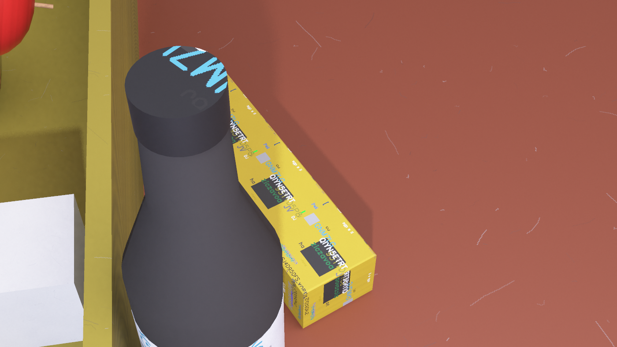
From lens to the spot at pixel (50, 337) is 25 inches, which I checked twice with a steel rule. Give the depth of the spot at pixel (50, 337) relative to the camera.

The depth is 25 inches.

